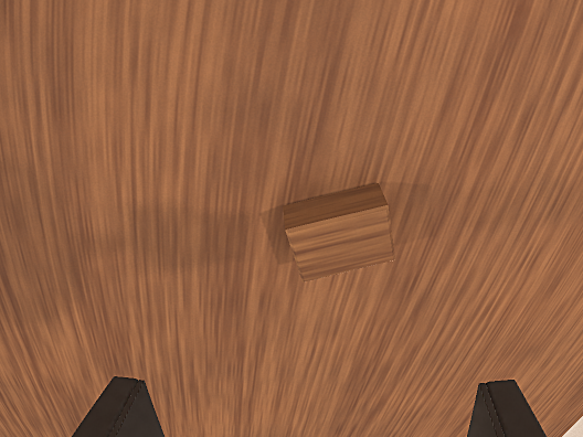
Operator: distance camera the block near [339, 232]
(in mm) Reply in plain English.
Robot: It's about 181 mm away.
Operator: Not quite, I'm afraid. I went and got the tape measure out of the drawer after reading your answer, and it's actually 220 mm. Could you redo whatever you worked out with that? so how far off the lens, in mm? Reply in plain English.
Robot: 220 mm from the camera.
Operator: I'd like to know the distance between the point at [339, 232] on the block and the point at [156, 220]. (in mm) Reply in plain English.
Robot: 98 mm
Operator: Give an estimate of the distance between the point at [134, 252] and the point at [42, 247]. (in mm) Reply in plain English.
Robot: 59 mm
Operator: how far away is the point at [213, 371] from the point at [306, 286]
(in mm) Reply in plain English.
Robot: It comes to 107 mm.
